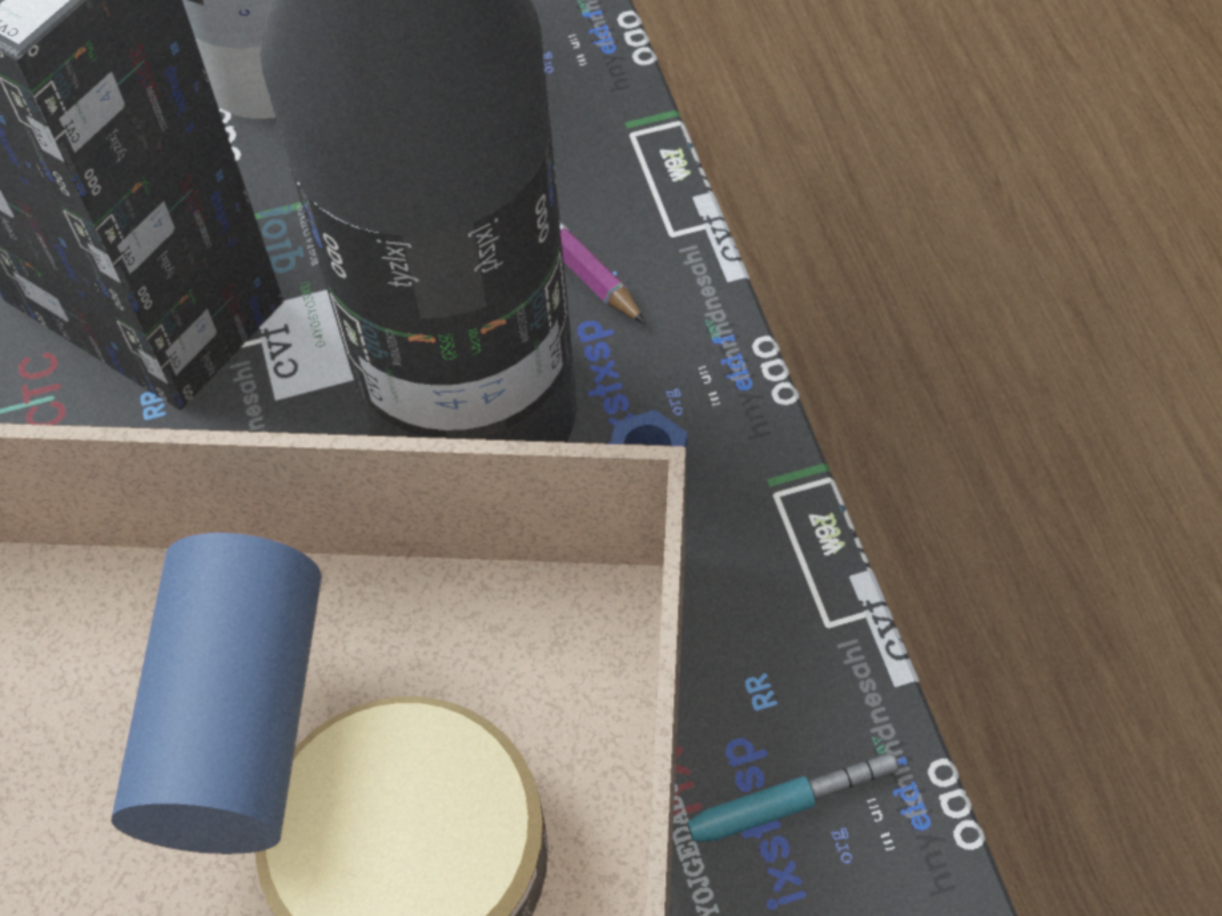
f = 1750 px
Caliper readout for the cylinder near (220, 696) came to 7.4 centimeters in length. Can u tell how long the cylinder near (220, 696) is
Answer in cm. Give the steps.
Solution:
Actual size ≈ 7.4 cm (as stated)
So the length is 7.4 cm.
